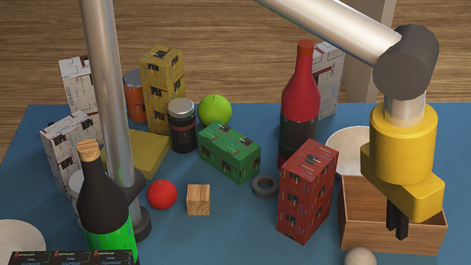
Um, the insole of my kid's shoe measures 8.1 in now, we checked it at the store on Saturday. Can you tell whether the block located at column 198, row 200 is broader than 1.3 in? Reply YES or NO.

YES

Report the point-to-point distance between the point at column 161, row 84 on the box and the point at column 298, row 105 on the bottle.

11.9 in

